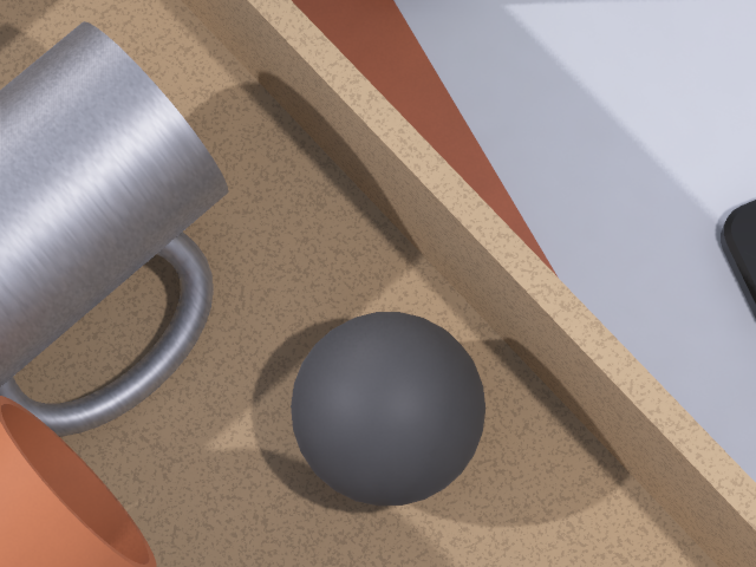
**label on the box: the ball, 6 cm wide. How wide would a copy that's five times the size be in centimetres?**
30 cm

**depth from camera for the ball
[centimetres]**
68.6 cm

